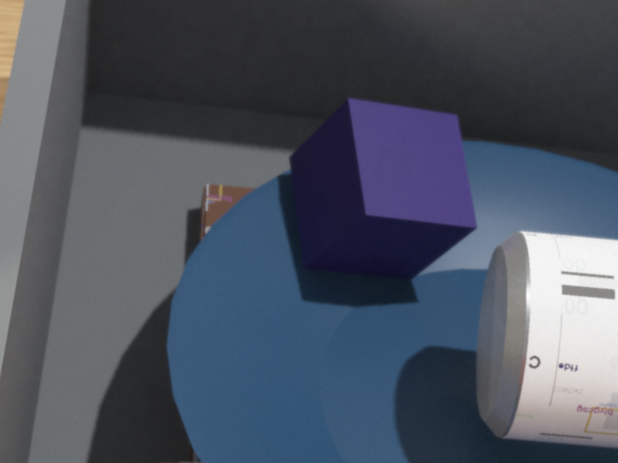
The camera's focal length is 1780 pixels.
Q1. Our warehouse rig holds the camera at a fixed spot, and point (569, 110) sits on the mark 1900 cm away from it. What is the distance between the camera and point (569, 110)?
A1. It looks closer to 56.6 cm, so I'd double-check that 1900 cm.

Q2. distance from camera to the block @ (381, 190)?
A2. The block @ (381, 190) sits about 47.9 cm away.

